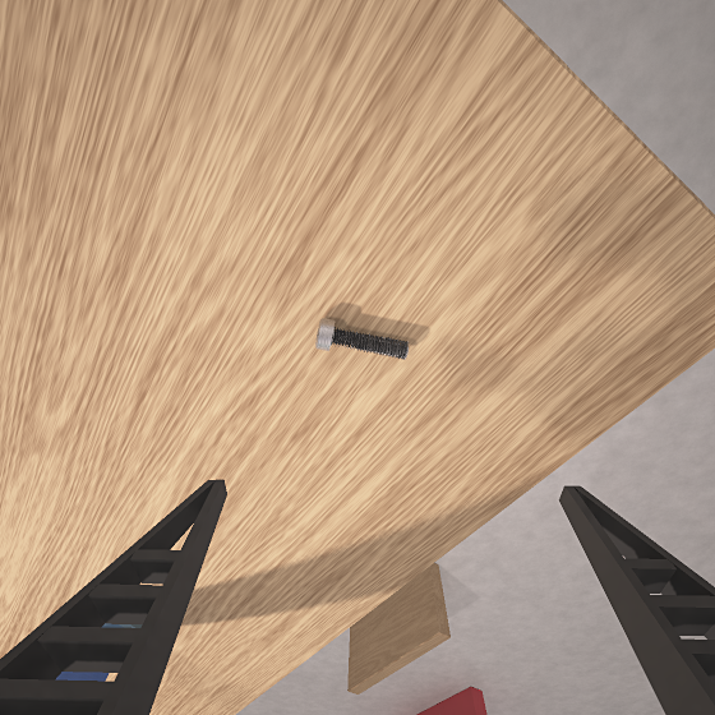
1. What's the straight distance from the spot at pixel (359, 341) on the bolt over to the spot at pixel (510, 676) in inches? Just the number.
107.5
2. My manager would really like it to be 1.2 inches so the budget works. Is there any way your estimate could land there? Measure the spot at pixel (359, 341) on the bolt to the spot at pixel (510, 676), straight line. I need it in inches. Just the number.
107.5
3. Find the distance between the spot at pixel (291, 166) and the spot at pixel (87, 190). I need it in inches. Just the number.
4.3
